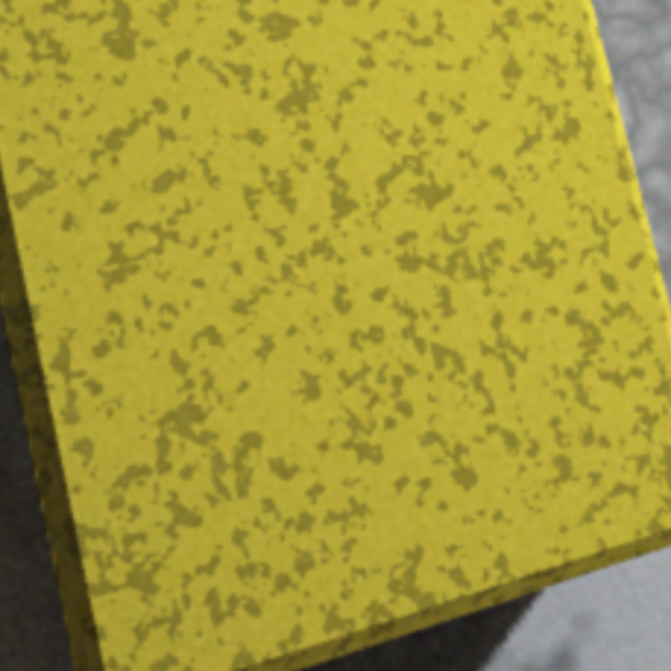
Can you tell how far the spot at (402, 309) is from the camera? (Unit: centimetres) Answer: 11.8
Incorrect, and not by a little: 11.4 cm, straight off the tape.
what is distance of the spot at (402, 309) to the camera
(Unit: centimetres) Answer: 11.4
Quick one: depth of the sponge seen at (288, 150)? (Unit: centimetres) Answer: 11.2
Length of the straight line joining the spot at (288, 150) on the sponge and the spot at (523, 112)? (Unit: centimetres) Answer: 2.2
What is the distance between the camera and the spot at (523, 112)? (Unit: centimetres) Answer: 11.8
